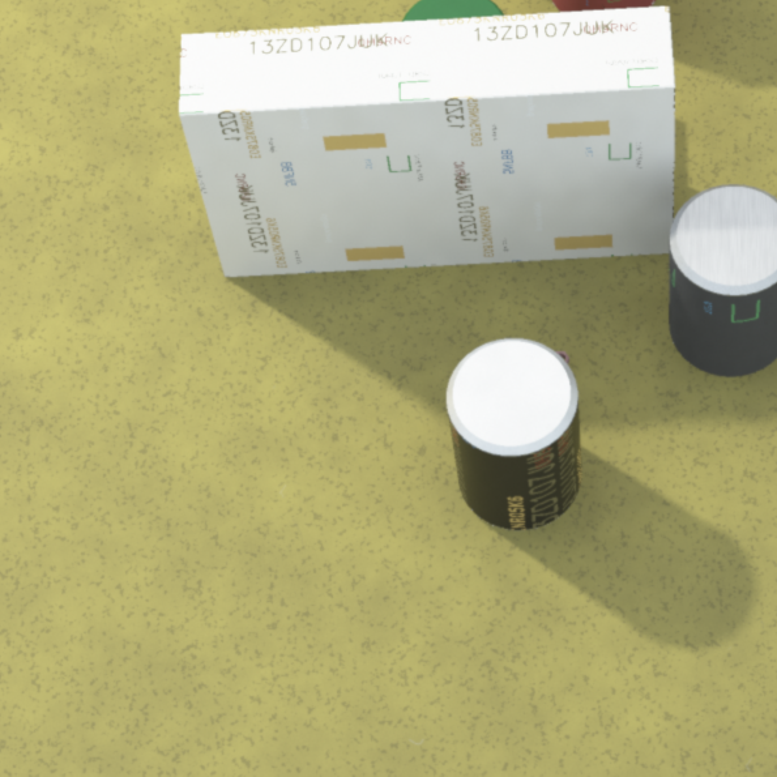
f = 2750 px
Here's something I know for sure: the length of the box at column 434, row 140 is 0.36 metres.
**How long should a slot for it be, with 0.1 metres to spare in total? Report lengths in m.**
0.46

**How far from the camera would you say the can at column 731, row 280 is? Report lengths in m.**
2.01

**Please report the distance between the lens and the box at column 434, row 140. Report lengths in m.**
2.03

